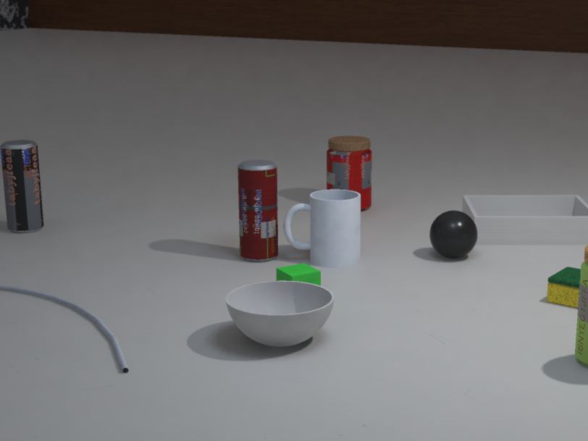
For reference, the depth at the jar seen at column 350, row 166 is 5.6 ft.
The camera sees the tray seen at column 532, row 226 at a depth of 5.1 ft.
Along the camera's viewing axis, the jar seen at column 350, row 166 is 5.6 ft out.
